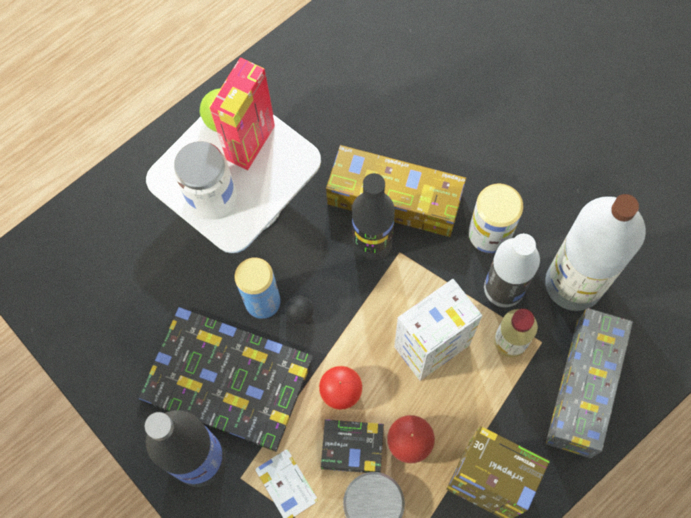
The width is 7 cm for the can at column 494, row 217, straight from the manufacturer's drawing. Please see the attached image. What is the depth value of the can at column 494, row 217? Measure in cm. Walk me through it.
Real size ~ 7.0 cm (given)
Endpoints: (474, 210), (515, 226)
Size in pixels = sqrt((515 - 474)**2 + (226 - 210)**2) = 44 px
Focal length ~ 980 px
Depth = focal length * real size / size in pixels = 980 * 7.0 / 44 = 155.9 cm
